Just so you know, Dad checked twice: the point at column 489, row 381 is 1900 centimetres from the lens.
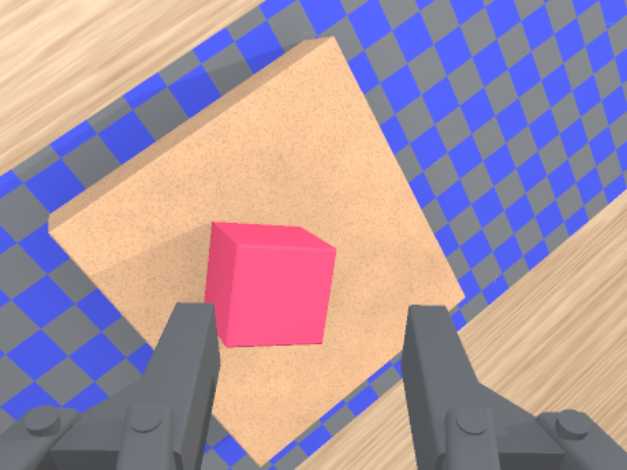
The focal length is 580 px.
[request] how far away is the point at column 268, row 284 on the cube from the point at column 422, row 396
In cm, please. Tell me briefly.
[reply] approx 14.1 centimetres
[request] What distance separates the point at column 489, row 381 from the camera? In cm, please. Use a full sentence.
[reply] It looks closer to 40.7 centimetres, so I'd double-check that 1900 centimetres.
